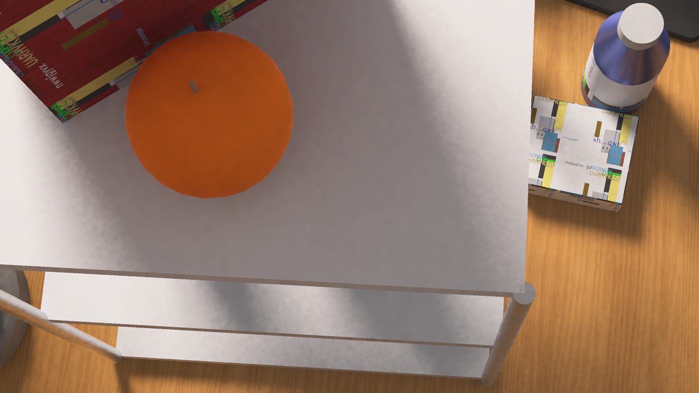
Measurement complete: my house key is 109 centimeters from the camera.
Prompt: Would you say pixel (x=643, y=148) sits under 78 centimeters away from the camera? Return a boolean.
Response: False

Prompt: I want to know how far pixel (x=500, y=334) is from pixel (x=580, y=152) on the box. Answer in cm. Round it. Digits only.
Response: 31

